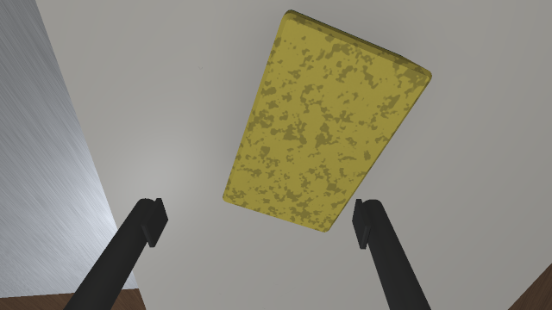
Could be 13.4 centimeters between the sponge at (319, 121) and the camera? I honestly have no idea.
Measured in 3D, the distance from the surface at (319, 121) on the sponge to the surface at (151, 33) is 10.4 centimeters.
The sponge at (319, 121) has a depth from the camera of 12.4 centimeters.
